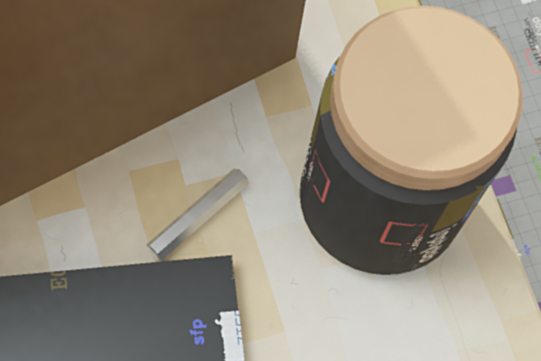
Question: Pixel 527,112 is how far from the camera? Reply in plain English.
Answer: Seen from the camera, pixel 527,112 lies at a depth of 146 centimetres.

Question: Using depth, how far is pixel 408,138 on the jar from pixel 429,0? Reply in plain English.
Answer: Taking depth into account, pixel 408,138 on the jar and pixel 429,0 are 112 centimetres apart.

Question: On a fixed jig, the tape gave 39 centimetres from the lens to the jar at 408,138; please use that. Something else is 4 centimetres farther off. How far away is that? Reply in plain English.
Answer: It works out to 43 centimetres.

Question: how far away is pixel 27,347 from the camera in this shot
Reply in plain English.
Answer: Pixel 27,347 is at a depth of 46 centimetres.

